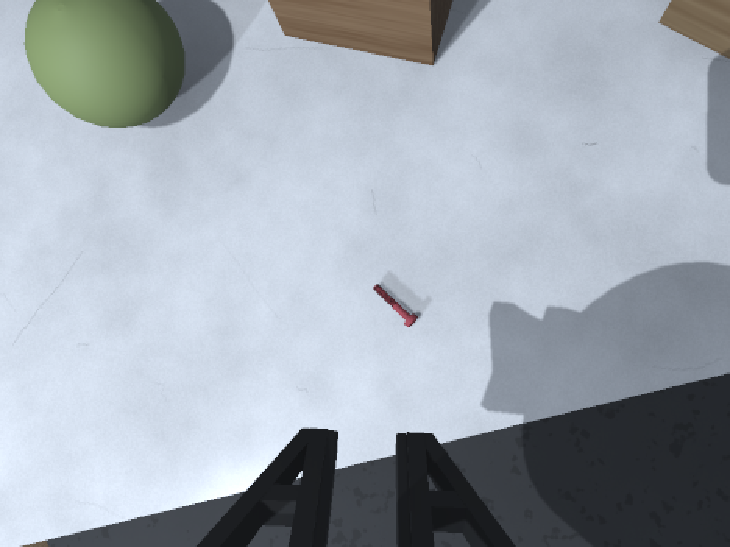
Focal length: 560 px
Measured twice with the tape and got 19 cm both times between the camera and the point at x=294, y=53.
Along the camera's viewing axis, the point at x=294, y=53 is 19 cm out.
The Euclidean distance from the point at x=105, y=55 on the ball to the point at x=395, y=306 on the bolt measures 11 cm.
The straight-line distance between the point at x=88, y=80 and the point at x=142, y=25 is 2 cm.
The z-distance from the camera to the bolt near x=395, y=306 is 16 cm.
